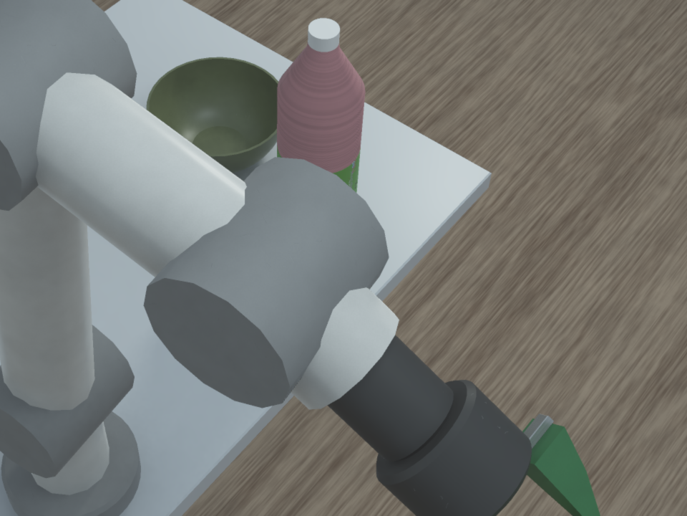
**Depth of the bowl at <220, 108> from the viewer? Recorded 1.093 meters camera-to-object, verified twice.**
1.093 meters

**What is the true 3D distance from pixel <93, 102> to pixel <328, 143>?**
0.383 meters

